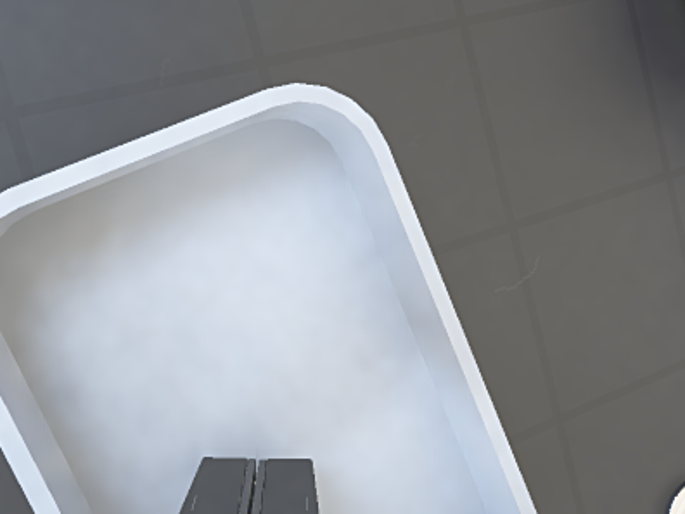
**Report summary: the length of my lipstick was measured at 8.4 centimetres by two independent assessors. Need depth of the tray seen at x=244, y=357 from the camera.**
It's about 13.8 centimetres away.

